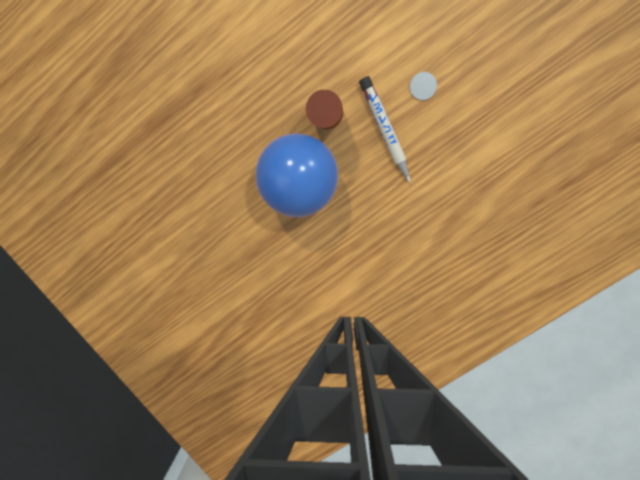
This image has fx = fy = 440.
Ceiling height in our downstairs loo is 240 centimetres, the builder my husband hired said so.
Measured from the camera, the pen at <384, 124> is 36 centimetres away.
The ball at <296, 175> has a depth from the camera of 32 centimetres.
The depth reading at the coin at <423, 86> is 36 centimetres.
